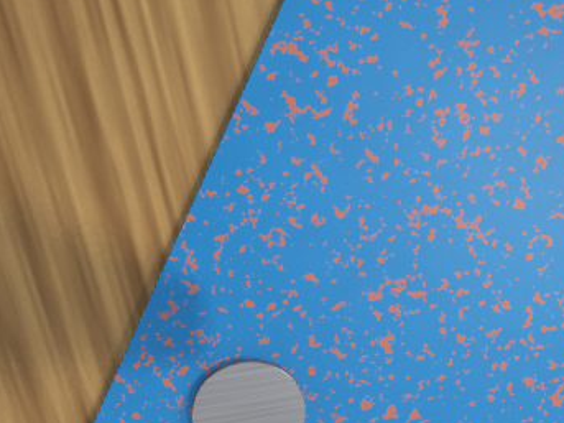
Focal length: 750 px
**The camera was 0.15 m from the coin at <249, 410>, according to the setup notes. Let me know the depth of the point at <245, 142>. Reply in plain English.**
Depth: 0.138 m.

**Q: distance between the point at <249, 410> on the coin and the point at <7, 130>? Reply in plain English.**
0.072 m

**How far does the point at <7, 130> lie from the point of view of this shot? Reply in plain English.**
The depth is 0.134 m.

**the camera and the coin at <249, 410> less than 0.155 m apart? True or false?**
true

